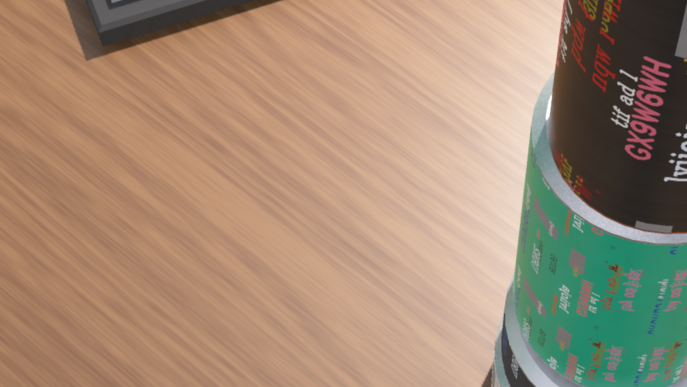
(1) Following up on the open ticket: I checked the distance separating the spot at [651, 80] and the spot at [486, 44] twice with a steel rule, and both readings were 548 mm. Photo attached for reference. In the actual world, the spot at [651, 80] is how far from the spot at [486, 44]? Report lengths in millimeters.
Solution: 548 mm.
